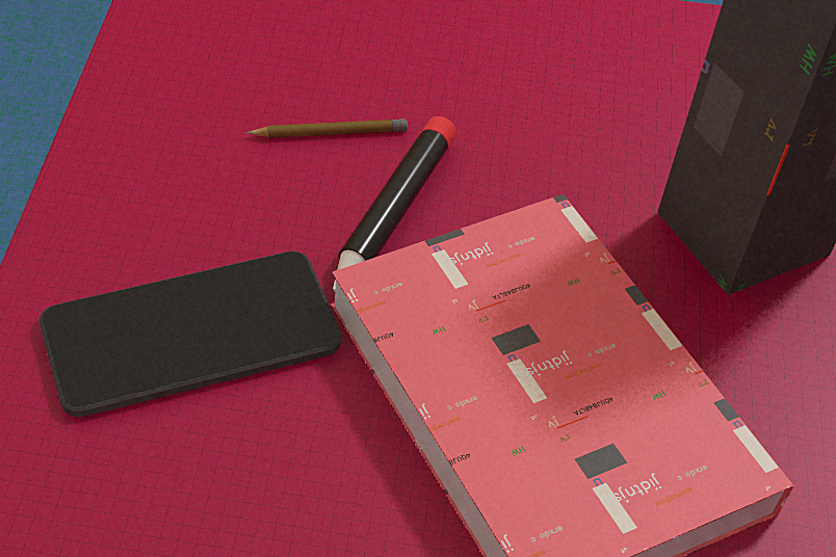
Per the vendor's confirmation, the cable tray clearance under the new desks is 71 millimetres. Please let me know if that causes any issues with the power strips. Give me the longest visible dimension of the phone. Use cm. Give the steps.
Distance from the camera: about 72.7 cm
Opposite edges: (50, 365), (324, 297)
Size in the image = sqrt((324 - 50)^2 + (365 - 297)^2) = 282 px
Focal length: about 1370 px
Real size = distance from the camera * size in the image / focal length = 72.7 * 282 / 1370 = 15.0 cm
